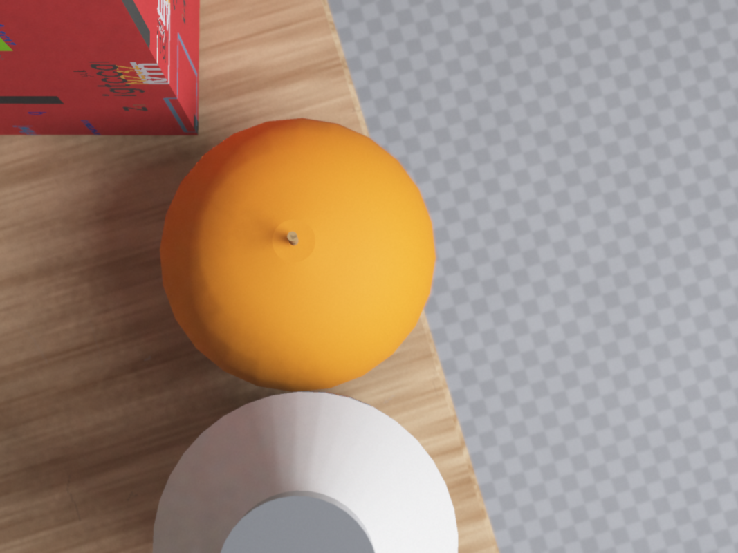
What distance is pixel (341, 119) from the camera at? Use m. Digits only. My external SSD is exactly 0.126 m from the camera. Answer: 0.414
